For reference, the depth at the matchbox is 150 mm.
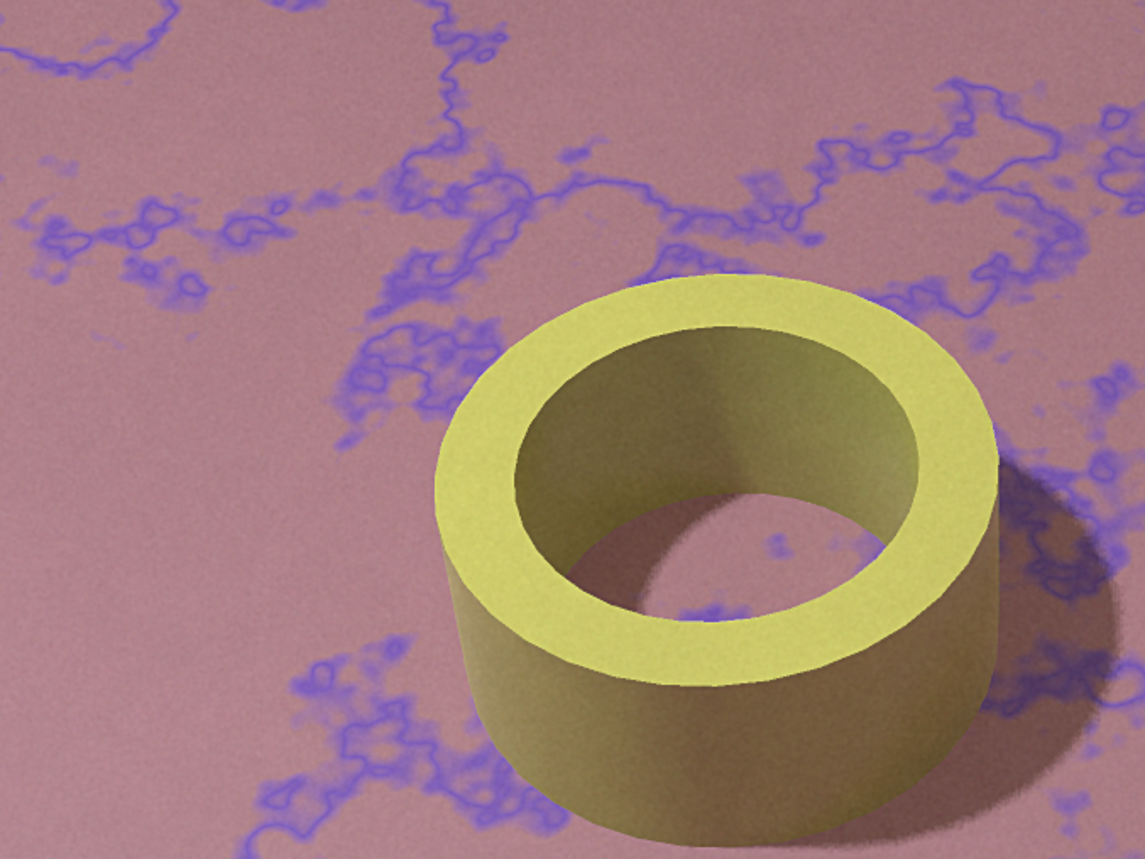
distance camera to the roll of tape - 641 mm
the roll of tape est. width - 101 mm
